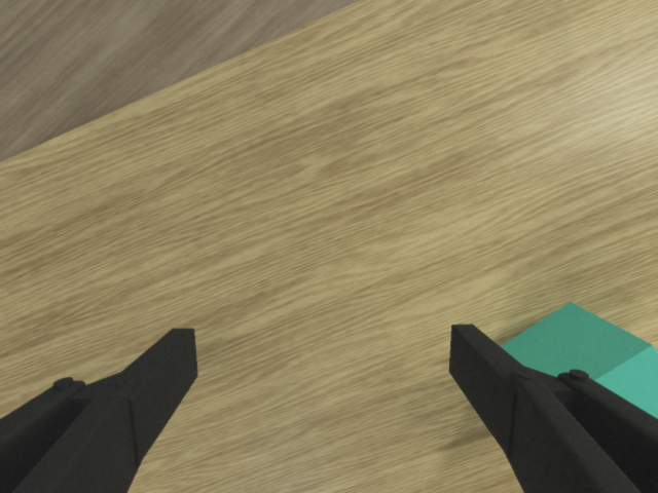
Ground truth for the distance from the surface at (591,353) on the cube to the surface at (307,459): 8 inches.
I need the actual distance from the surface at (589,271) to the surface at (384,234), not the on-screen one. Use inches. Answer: roughly 5.6 inches
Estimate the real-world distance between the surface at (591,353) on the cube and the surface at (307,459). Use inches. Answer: 8 inches
